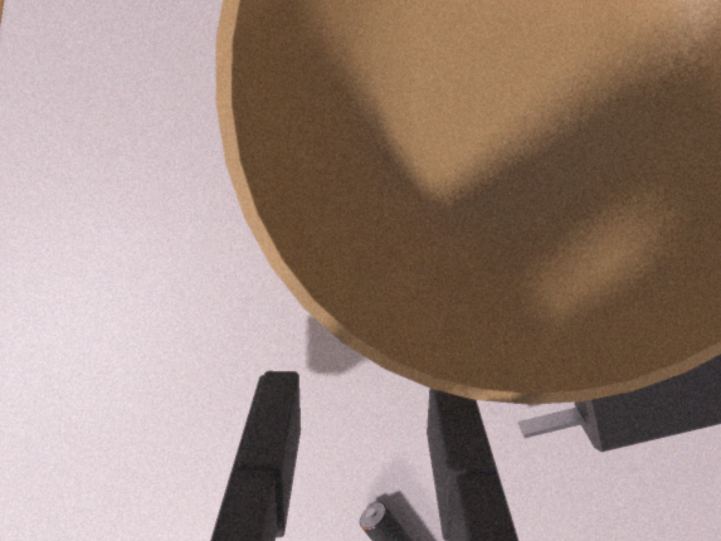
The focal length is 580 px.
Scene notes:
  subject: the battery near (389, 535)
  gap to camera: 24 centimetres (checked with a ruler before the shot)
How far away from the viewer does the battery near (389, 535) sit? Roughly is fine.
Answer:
24 centimetres
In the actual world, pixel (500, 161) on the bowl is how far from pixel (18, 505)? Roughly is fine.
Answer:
25 centimetres
